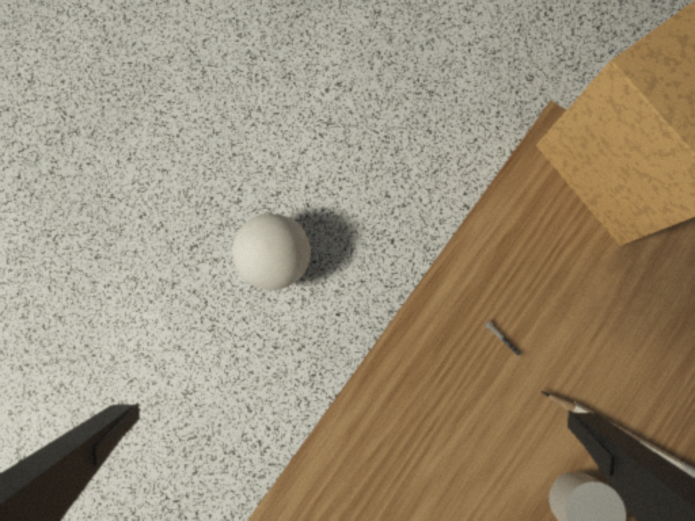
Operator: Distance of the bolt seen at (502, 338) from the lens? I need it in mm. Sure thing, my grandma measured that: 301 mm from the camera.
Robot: 301
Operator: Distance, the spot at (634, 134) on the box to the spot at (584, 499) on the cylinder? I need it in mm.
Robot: 181
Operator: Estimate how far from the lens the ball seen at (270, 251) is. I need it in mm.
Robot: 273
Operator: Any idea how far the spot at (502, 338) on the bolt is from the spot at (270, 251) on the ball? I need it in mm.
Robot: 140
